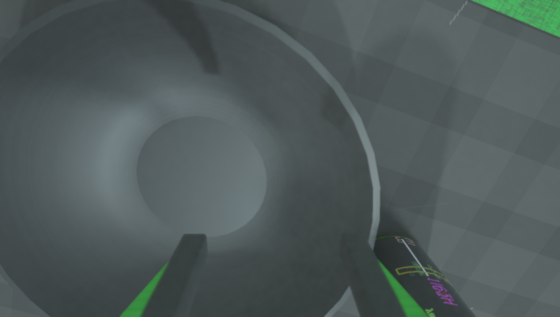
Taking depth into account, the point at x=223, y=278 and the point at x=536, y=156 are 20.4cm apart.
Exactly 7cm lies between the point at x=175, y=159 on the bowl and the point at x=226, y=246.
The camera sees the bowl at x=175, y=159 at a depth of 18.4cm.
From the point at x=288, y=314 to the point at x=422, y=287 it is 7.8cm.
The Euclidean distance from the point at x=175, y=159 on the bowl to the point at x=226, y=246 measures 7cm.
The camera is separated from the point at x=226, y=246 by 20.2cm.
